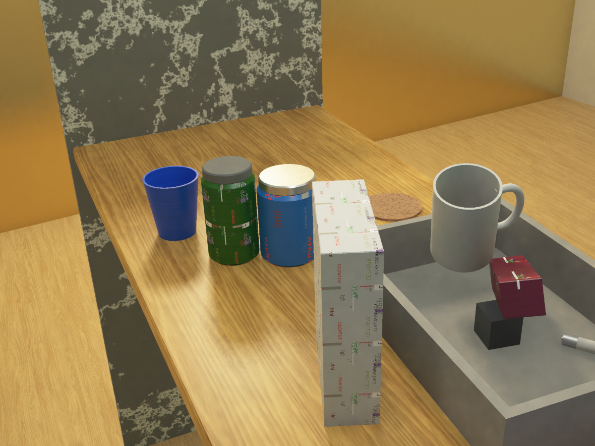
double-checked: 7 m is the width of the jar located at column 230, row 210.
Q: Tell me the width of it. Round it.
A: That 7 m doesn't fit this picture. I'd estimate 7 centimeters.
